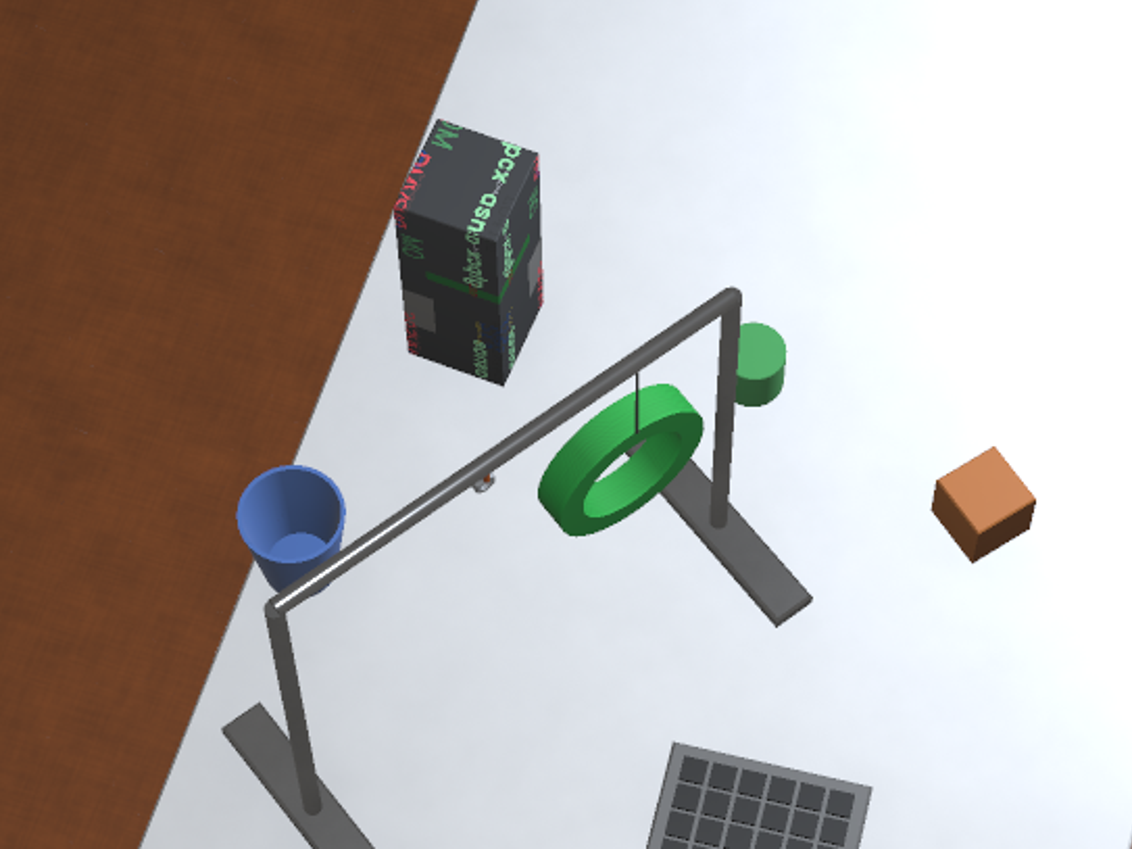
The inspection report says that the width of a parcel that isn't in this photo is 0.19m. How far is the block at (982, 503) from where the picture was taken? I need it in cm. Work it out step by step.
True size ≈ 5.9 cm
Edge pixels: (947, 531), (1019, 477)
Size in the image = √((1019 - 947)² + (531 - 477)²) = 90 px
Focal length ≈ 3630 px
Distance from the camera = focal length · true size / size in the image = 3630 · 5.9 / 90 = 238.0 cm
